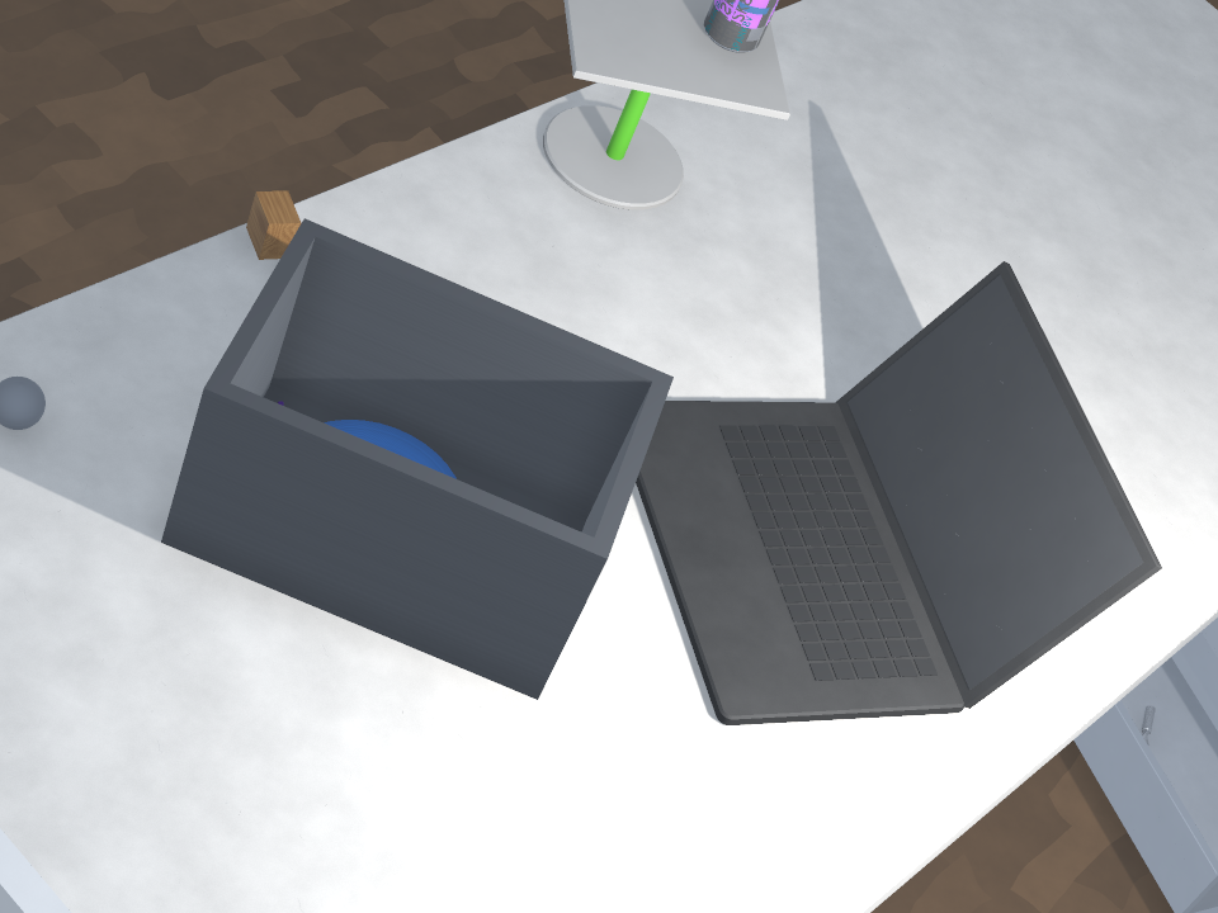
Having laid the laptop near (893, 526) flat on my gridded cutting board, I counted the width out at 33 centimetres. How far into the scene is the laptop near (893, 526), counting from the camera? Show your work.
Real size = 33.0 cm (as stated)
Endpoints: (681, 611), (1097, 439)
Size in the image = √((1097 − 681)² + (611 − 439)²) = 450 px
Focal length ≈ 2320 px
Depth = focal length × real size / size in the image = 2320 × 33.0 / 450 = 170.1 cm
